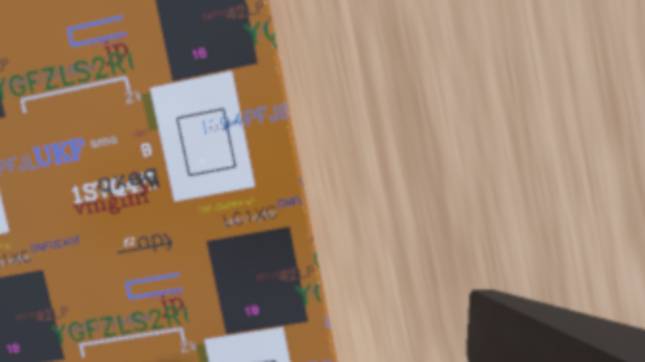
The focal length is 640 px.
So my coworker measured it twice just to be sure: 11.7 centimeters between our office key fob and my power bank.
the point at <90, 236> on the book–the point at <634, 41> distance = 15.6 centimeters
